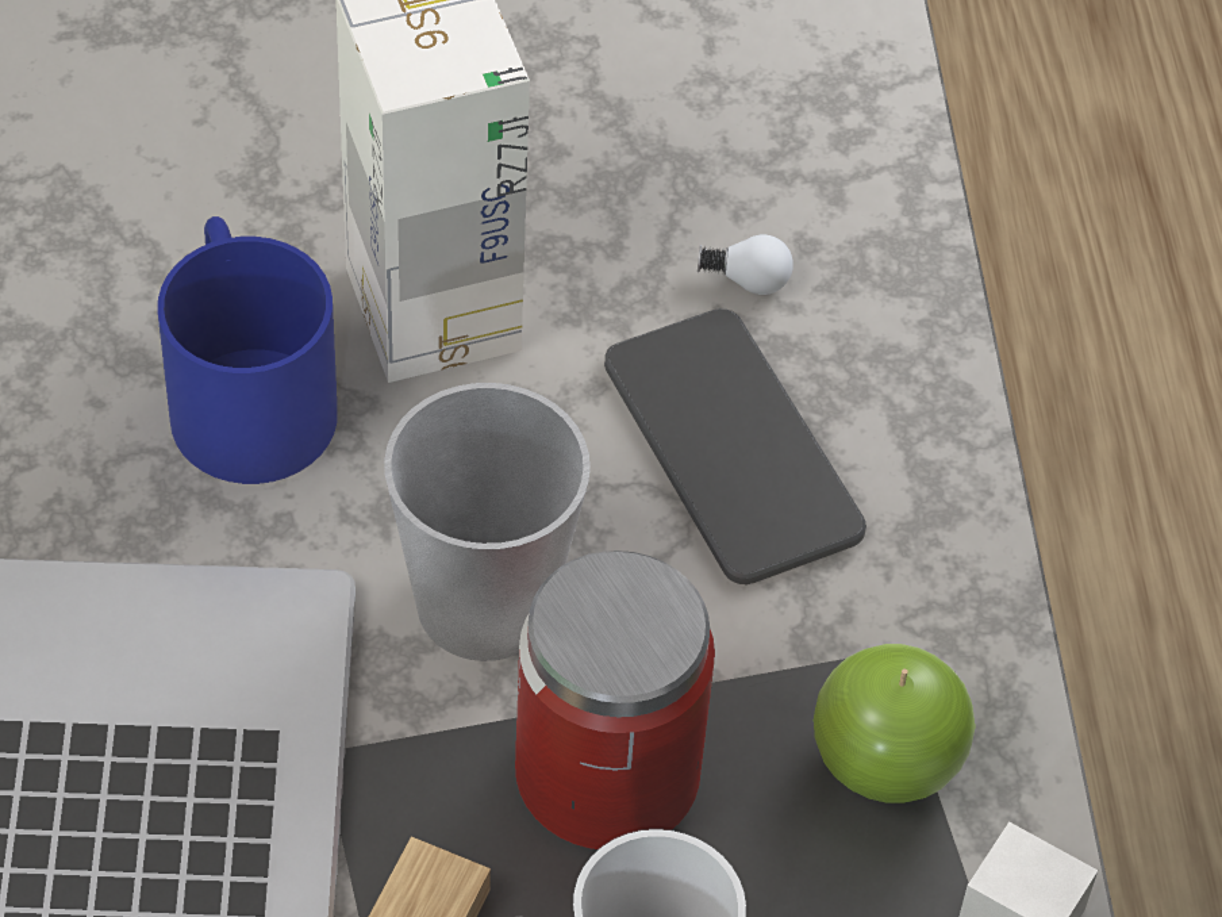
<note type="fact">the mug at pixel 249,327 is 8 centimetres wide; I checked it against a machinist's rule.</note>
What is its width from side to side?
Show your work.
True size: about 8.0 cm (given)
There's nothing to calculate: the width is 8.0 cm.
